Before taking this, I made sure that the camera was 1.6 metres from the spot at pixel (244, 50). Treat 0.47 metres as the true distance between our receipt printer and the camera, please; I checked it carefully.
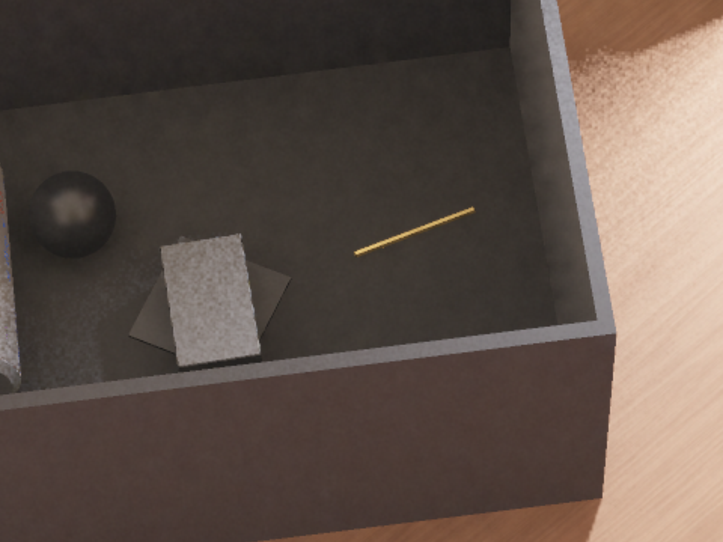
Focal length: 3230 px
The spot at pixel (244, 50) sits 1.6 metres from the camera.
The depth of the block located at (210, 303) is 1.53 metres.
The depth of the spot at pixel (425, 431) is 1.42 metres.
